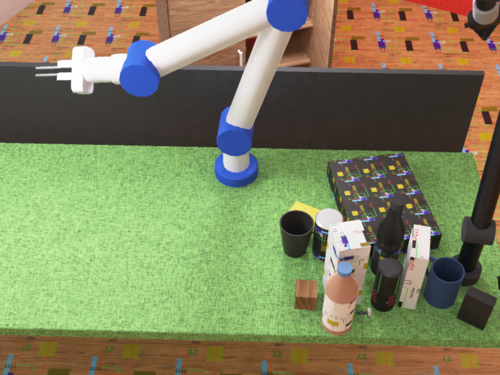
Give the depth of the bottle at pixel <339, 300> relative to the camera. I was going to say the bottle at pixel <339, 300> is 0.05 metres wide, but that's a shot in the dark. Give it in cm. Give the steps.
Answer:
Actual size ≈ 6.5 cm
Edges: (324, 295), (356, 301)
Size in the image = √((356 − 324)² + (301 − 295)²) = 33 px
Focal length ≈ 700 px
Depth = focal length × actual size / size in the image = 700 × 6.5 / 33 = 137.9 cm
